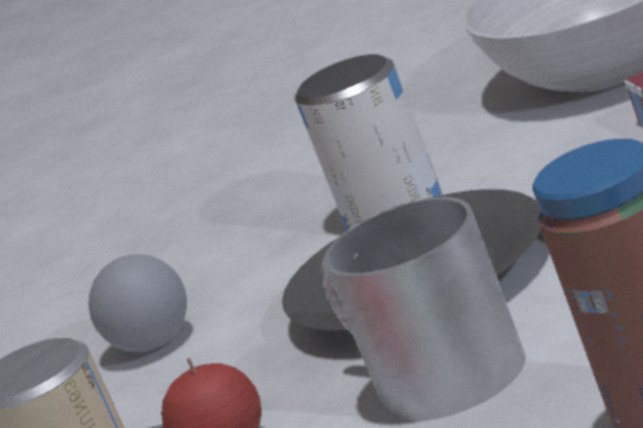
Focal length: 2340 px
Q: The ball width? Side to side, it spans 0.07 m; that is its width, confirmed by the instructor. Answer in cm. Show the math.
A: Physical span ≈ 7.0 cm (from the question)
No estimate is needed, so the answer is 7.0 cm.
